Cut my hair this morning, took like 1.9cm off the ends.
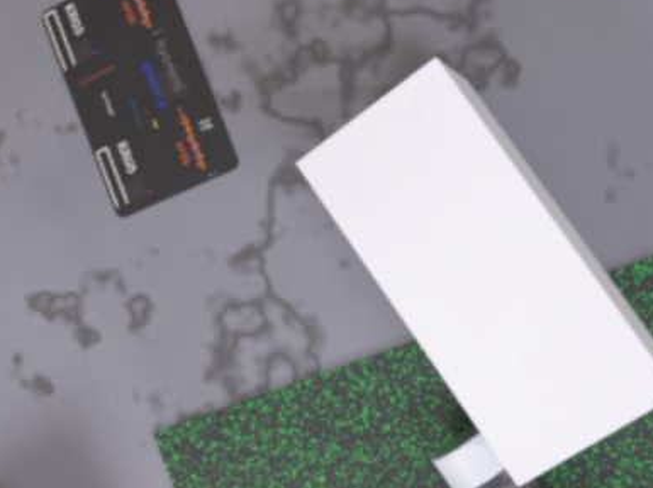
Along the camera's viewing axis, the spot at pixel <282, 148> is 34.5cm out.
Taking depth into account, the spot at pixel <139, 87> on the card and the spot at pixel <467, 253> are 15.7cm apart.
